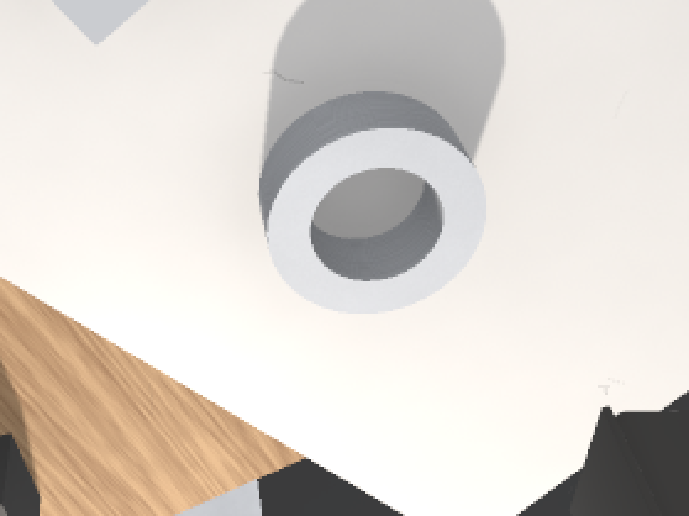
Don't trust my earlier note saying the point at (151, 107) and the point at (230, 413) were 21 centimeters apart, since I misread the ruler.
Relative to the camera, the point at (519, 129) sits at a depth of 27 centimeters.
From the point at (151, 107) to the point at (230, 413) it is 10.4 centimeters.
